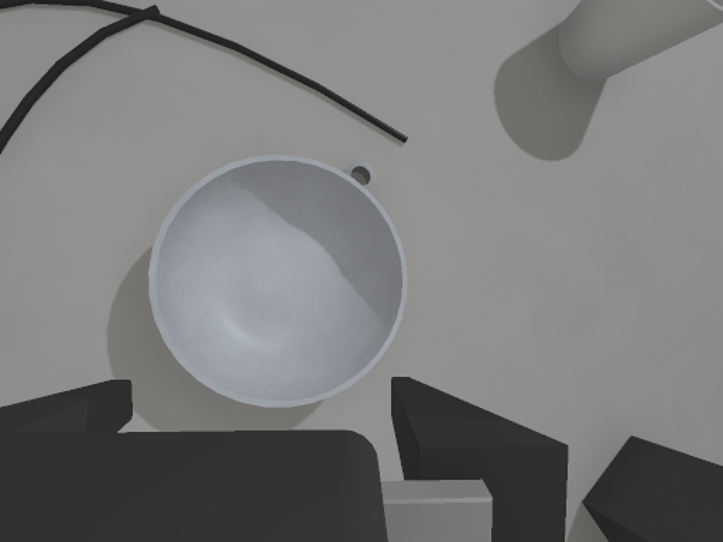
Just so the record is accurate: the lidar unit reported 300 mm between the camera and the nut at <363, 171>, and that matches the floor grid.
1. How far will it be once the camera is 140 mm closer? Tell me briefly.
It works out to 160 mm.
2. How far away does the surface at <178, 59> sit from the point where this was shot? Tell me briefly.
Depth: 270 mm.
